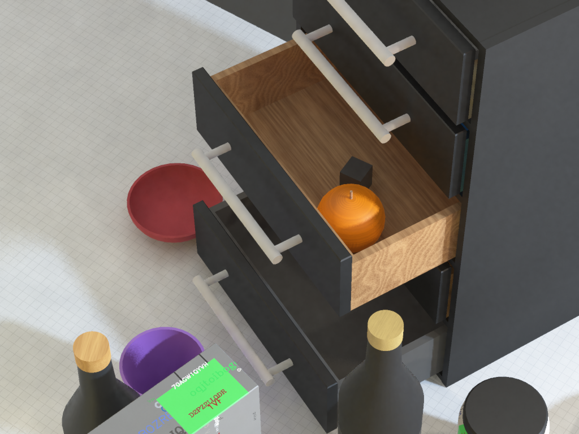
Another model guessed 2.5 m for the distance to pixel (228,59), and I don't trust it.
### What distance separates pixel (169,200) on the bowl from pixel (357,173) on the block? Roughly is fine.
0.3 m

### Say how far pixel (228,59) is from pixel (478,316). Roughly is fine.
0.5 m

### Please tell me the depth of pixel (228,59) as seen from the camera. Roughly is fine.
2 m

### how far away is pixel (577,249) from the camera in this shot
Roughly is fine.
1.6 m

